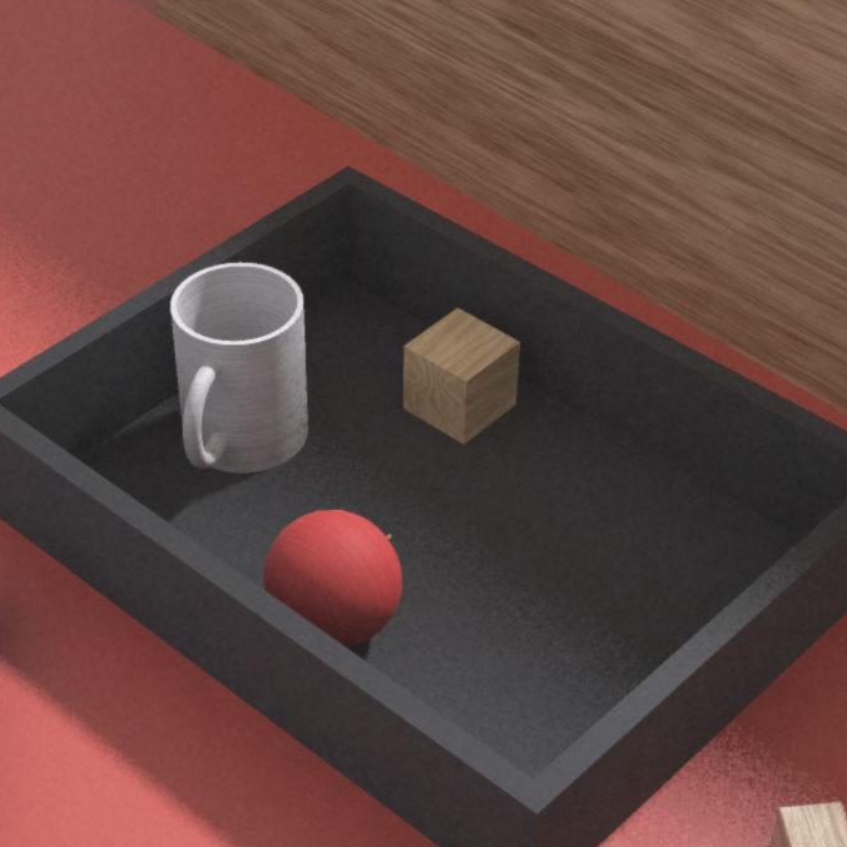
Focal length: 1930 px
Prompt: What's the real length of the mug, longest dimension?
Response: 116 millimeters or so.

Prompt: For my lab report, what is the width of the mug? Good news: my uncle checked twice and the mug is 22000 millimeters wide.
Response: It looks closer to 70 millimeters, so I'd double-check that 22000 millimeters.

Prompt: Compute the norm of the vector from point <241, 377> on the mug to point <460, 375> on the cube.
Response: They're about 125 millimeters apart.

